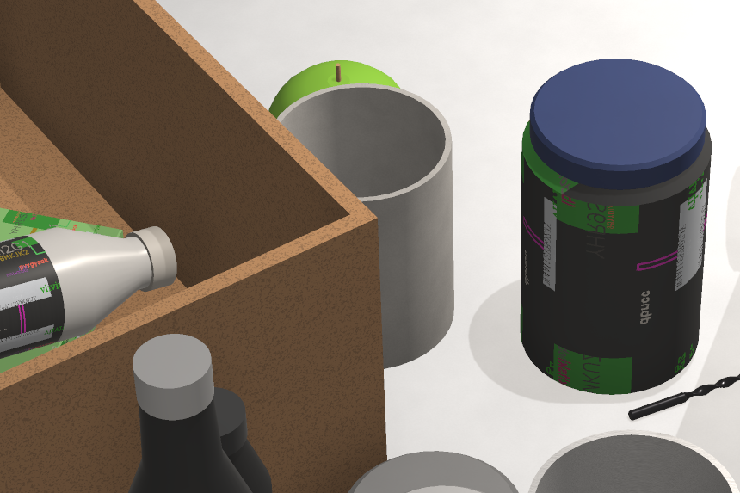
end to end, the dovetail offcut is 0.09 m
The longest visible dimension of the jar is 0.16 m.
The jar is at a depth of 1.31 m.
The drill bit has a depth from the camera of 1.39 m.
